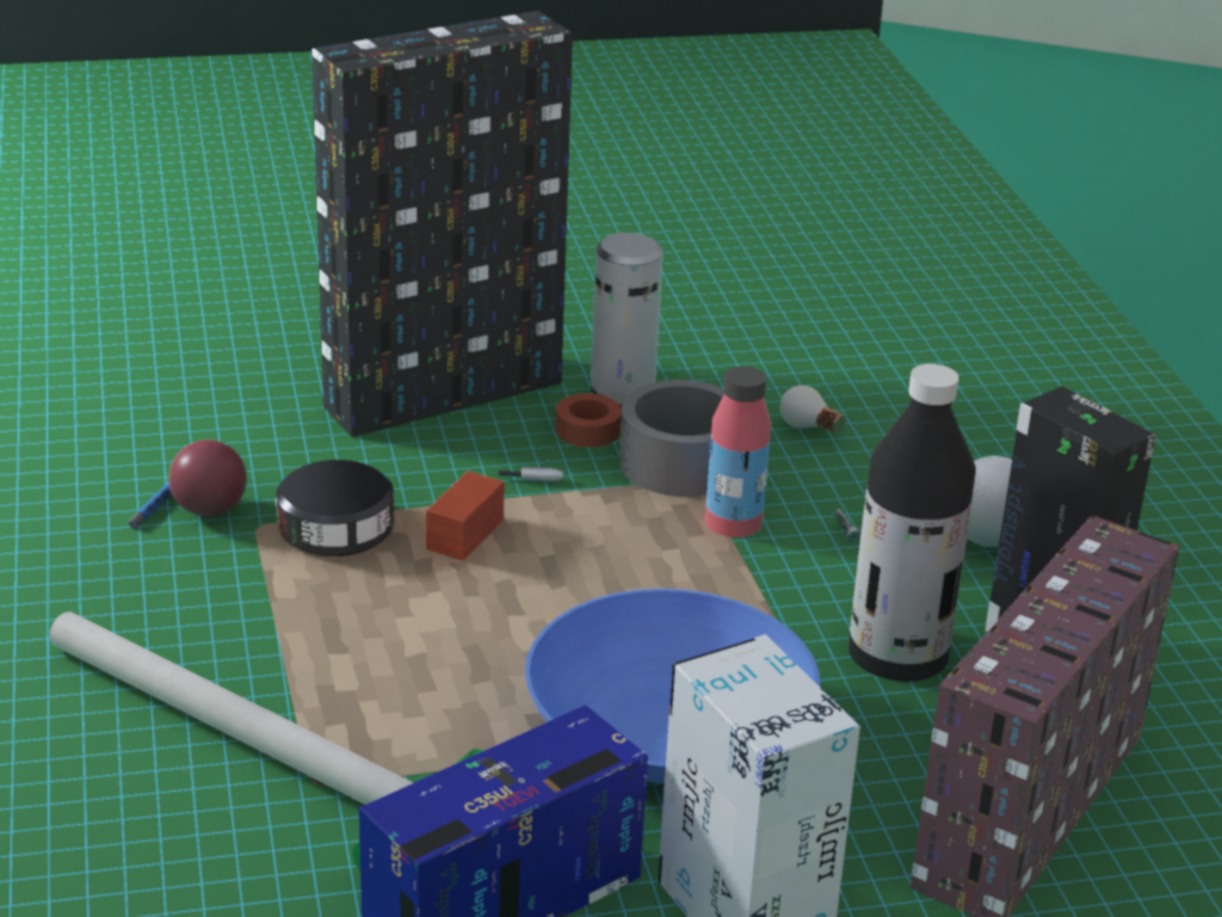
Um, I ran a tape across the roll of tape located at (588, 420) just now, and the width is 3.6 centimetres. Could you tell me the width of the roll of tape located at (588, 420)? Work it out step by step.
Physical span: about 3.6 cm (as stated)
There's nothing to calculate: the width is 3.6 cm.
